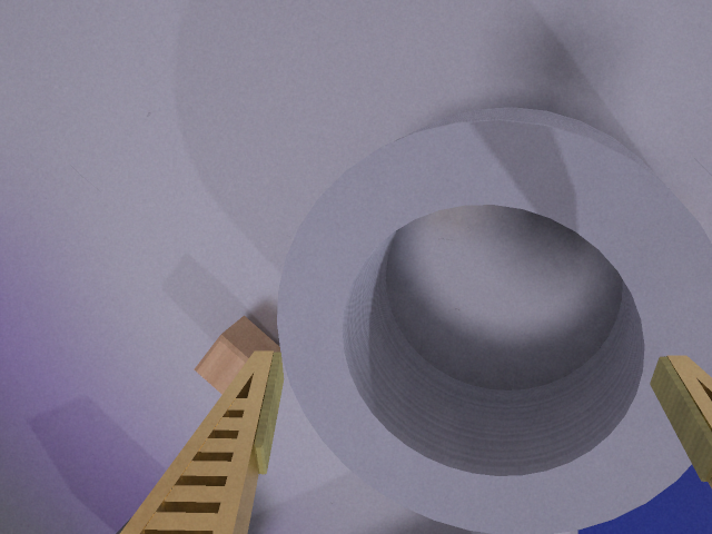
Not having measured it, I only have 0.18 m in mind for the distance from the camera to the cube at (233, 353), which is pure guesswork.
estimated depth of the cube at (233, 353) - 0.213 m
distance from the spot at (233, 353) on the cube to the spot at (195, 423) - 0.061 m
